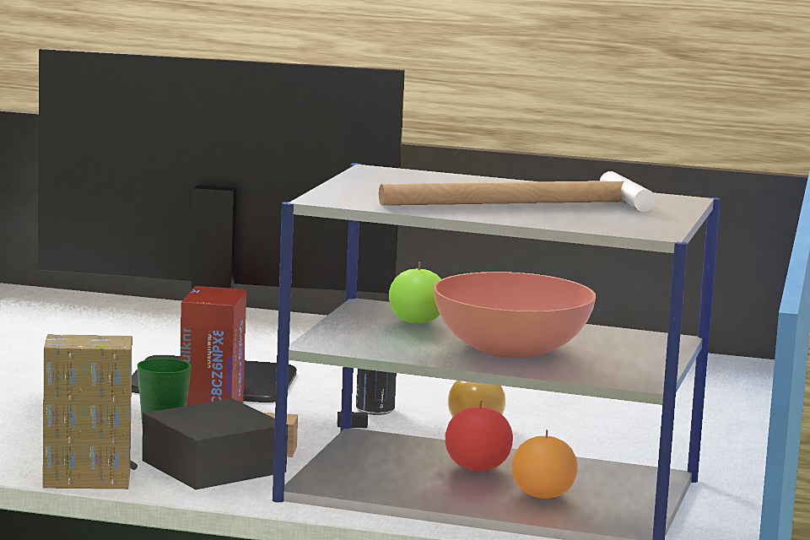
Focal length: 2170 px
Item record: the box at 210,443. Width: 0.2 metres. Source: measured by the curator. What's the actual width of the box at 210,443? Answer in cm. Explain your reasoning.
True size = 20.0 cm, as given
Answer: 20.0 cm
